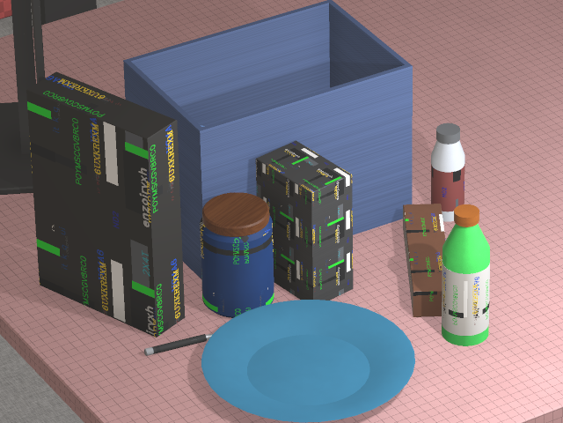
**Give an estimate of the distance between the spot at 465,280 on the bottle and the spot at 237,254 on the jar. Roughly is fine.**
0.3 m

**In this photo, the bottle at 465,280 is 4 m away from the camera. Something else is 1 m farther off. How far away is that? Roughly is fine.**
5 m

